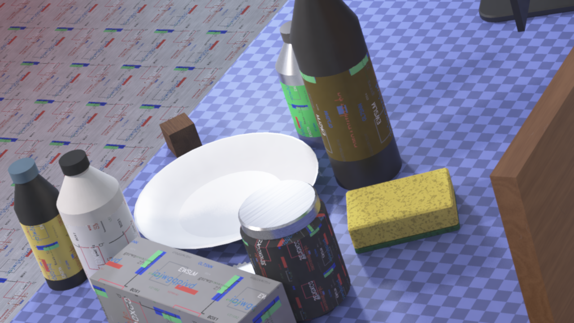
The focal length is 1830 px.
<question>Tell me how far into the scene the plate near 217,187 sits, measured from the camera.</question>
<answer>Estimated at 2.08 m.</answer>
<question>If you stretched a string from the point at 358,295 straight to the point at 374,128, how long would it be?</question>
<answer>~0.21 m</answer>
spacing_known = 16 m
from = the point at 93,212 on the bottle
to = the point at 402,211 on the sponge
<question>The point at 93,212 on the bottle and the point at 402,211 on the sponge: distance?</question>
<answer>16 m can't be right. It looks like about 0.32 m.</answer>
